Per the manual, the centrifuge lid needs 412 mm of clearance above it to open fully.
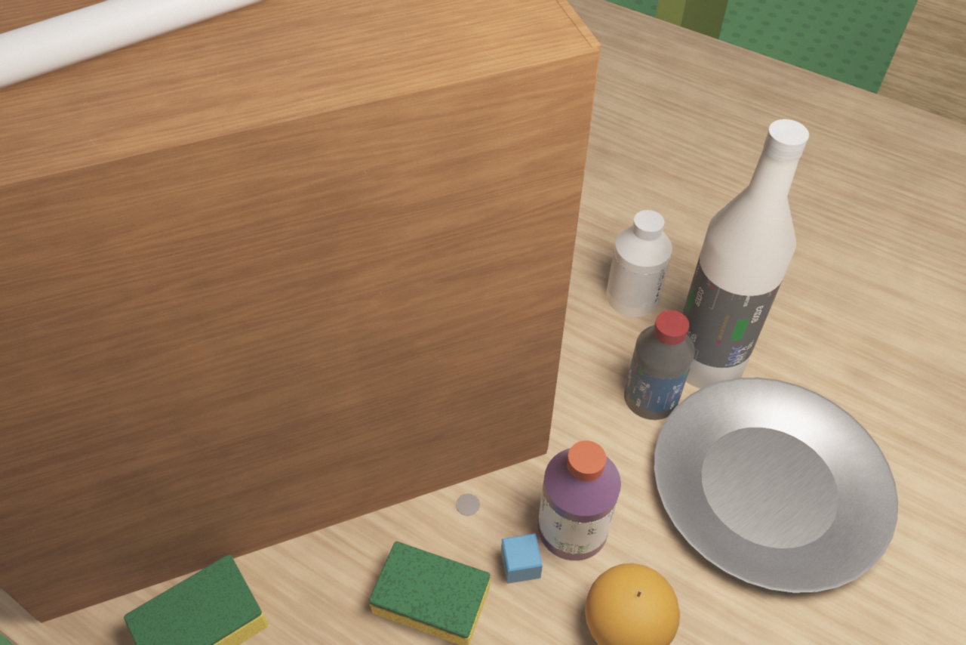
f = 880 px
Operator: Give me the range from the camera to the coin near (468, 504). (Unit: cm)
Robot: 81.1
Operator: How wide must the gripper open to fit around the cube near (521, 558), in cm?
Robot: 3.2
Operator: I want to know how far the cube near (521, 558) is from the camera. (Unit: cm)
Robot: 75
